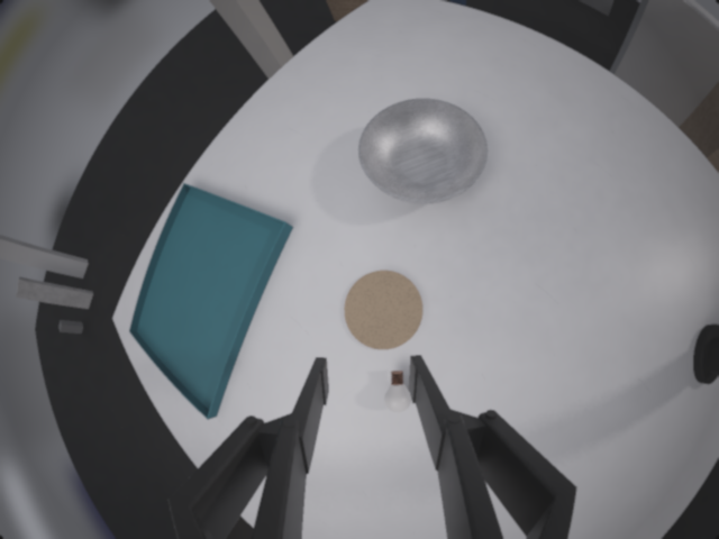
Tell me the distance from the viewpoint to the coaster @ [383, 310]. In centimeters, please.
30.1
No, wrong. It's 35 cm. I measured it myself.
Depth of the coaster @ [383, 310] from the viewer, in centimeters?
35
